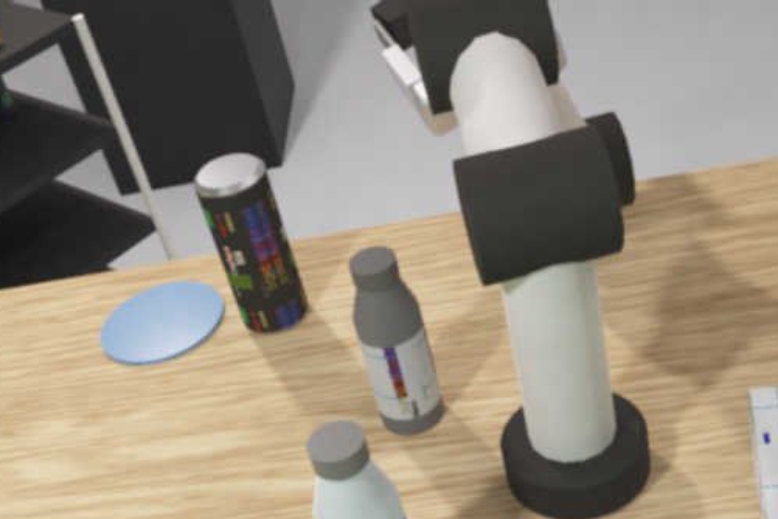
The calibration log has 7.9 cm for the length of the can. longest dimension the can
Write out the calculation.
True size = 7.9 cm (as stated)
No estimate is needed, so the answer is 7.9 cm.
